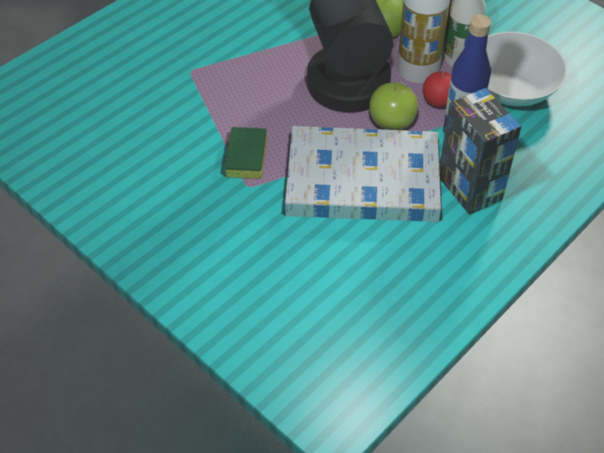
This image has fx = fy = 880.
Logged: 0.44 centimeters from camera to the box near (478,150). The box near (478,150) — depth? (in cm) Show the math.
0.44 centimeters can't be right, so I'll go by the picture.
Real size: about 11.1 cm
Opposite edges: (442, 145), (513, 157)
Size in the image = sqrt((513 - 442)^2 + (157 - 145)^2) = 72 px
Depth = focal length * real size / size in the image = 880 * 11.1 / 72 = 135.7 cm
